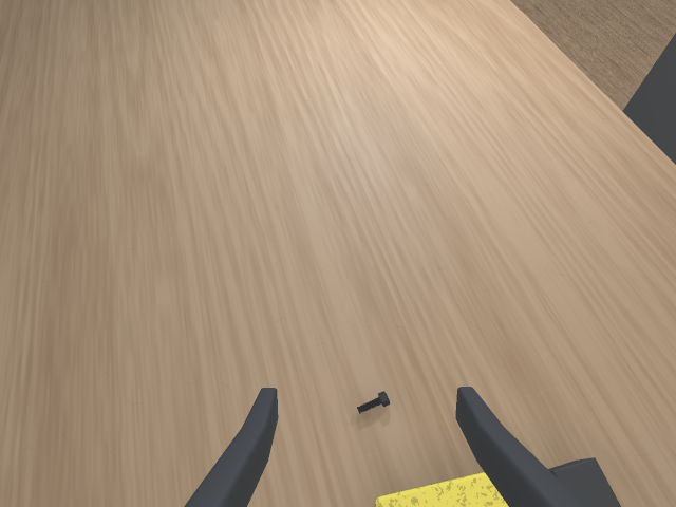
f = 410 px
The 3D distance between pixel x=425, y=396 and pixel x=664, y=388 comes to 0.18 meters.
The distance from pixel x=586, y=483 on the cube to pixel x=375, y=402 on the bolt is 0.14 meters.
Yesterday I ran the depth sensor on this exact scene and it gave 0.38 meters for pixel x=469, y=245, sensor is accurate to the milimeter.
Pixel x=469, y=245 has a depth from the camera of 0.38 meters.
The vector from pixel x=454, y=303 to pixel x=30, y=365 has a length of 0.37 meters.
